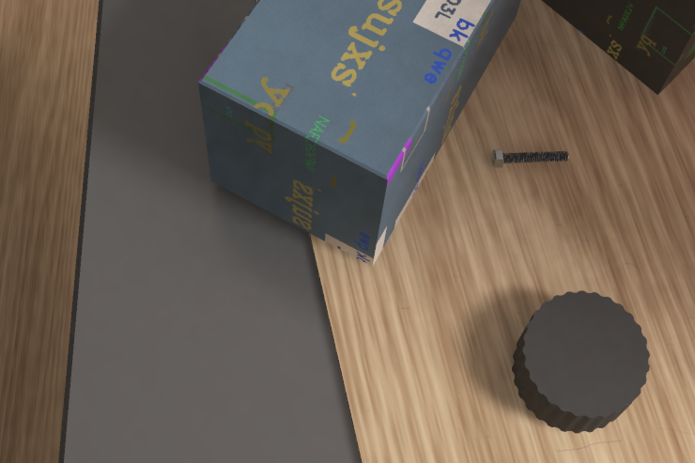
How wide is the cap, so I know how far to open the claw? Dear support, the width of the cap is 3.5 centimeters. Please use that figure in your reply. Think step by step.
Real span = 3.5 cm, as given
So the width is 3.5 cm.
